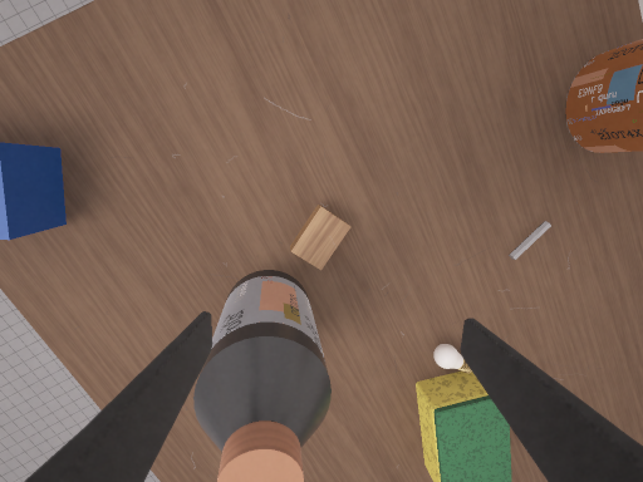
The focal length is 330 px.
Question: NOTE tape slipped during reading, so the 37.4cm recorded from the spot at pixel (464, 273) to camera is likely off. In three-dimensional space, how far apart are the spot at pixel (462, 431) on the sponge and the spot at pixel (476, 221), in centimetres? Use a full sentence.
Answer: The straight-line distance between the spot at pixel (462, 431) on the sponge and the spot at pixel (476, 221) is 16.5cm.

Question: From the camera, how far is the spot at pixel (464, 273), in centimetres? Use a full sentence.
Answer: The z-distance from the camera to the spot at pixel (464, 273) is 27.6cm.

